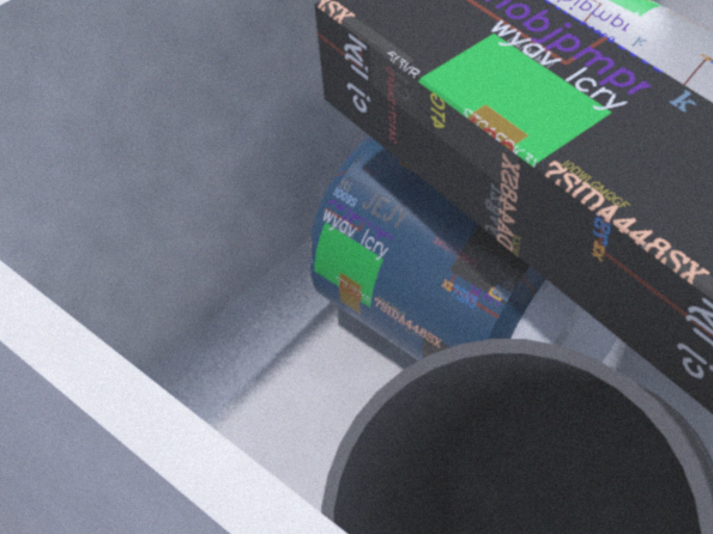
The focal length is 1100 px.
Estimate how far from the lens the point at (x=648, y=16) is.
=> 33.6 cm
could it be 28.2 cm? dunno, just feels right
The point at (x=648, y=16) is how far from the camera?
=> 33.6 cm
